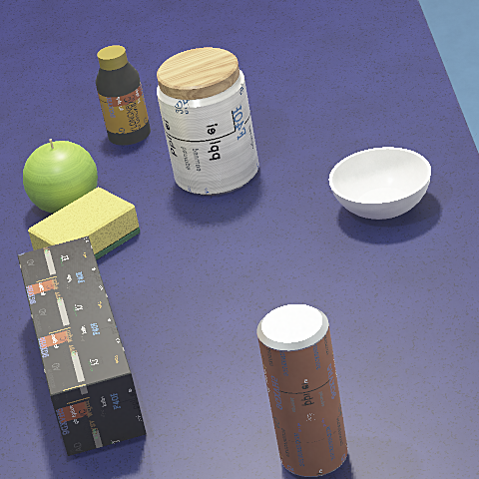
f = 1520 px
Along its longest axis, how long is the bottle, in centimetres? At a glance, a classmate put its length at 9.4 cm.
10.8 cm
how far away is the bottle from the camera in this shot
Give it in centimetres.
160 cm
